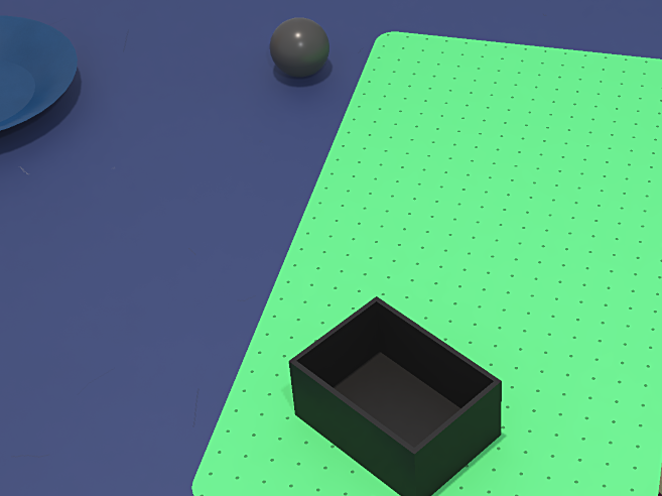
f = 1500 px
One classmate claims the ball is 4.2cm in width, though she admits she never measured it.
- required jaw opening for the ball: 4.1cm
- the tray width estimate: 10.7cm
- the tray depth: 84.3cm
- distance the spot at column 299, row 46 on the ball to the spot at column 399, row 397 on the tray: 31cm
